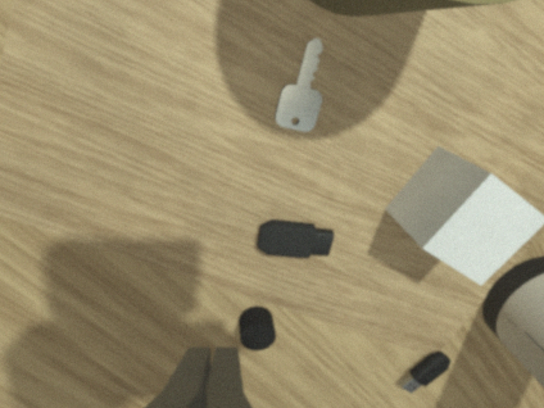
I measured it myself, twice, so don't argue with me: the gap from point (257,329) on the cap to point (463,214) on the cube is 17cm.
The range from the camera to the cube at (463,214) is 22.8cm.
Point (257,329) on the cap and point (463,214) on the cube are 17cm apart.
